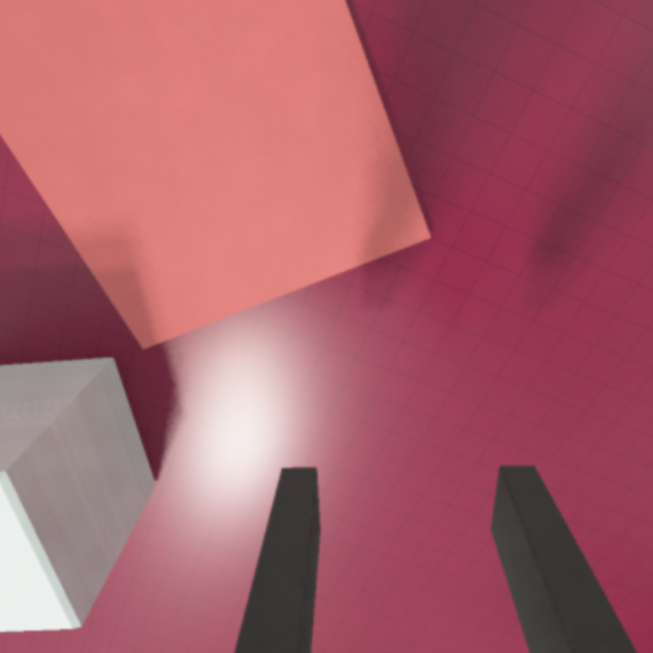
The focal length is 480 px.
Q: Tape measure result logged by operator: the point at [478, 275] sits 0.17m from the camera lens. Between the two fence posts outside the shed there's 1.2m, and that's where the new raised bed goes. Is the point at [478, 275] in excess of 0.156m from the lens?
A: yes
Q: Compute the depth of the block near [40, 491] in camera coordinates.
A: 0.151m
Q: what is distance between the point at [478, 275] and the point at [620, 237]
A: 0.049m
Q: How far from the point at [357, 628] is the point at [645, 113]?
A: 0.265m
